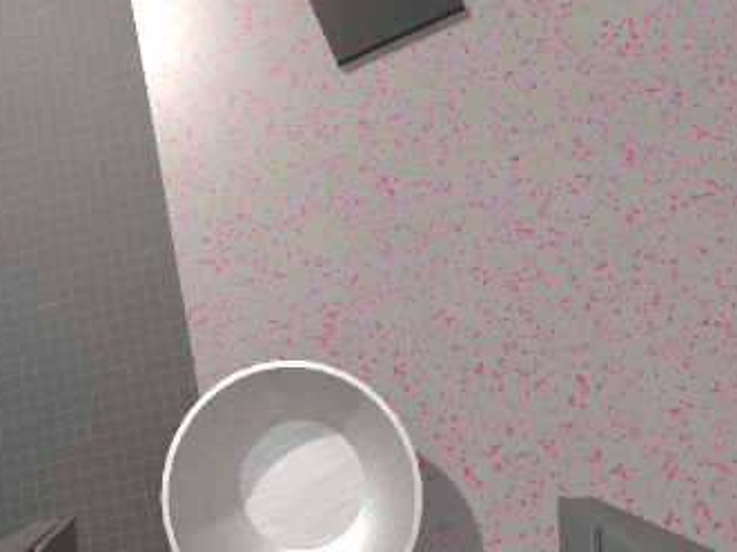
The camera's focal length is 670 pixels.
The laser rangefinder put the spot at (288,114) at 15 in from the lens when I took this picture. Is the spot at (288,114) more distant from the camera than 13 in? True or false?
true
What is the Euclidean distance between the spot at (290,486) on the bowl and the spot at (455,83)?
9 in
